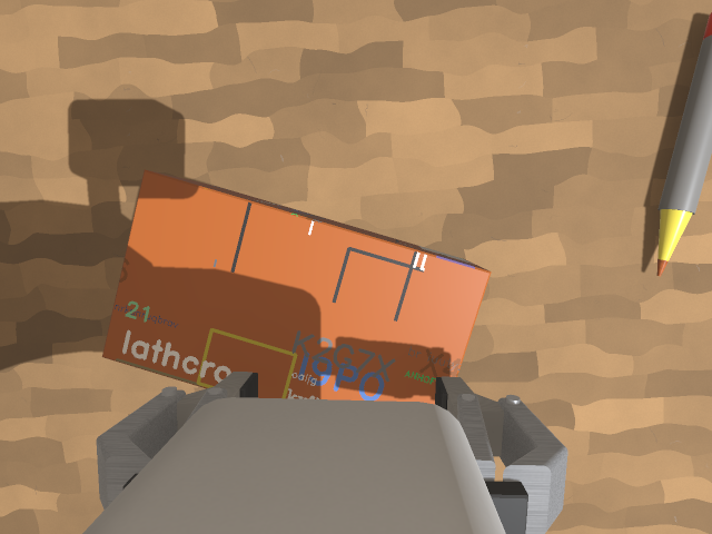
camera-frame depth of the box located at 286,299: 0.179 meters
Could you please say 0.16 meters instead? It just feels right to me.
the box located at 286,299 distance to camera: 0.179 meters
